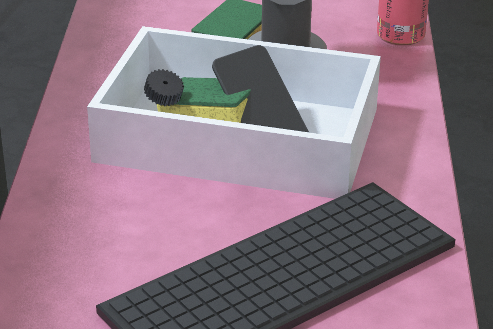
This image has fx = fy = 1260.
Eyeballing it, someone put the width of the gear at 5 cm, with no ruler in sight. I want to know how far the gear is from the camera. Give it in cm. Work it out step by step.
Actual span ≈ 4.4 cm
Endpoints: (146, 81), (182, 93)
Span in the image = √((182 - 146)² + (93 - 81)²) = 38 px
Depth = focal length × actual span / span in the image = 1260 × 4.4 / 38 = 145.9 cm
